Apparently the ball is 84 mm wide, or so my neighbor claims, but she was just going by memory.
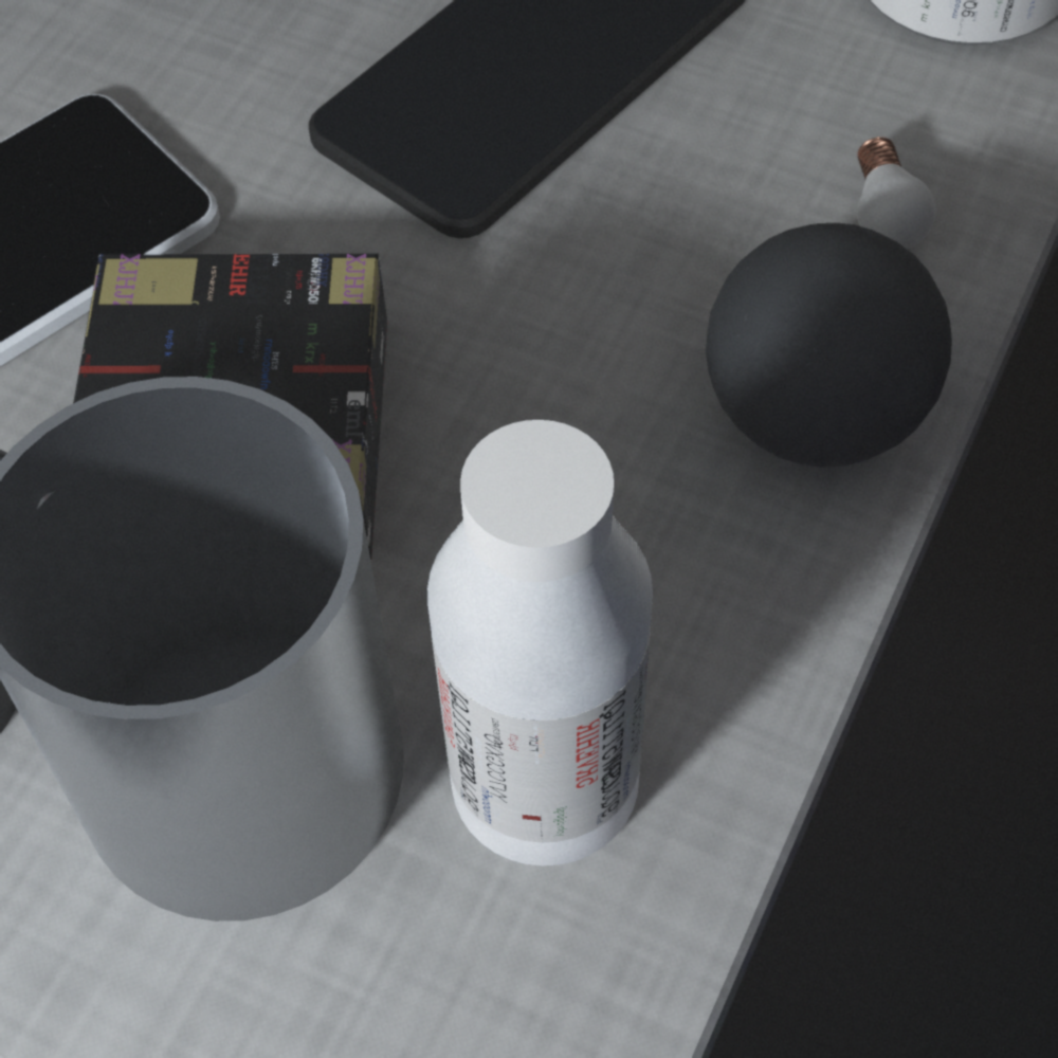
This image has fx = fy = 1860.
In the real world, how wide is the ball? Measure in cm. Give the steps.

Depth ≈ 49.7 cm
Edge pixels: (721, 291), (937, 399)
Apparent size = √((937 − 721)² + (399 − 291)²) = 241 px
Actual size = depth × apparent size / focal length = 49.7 × 241 / 1860 = 6.4 cm
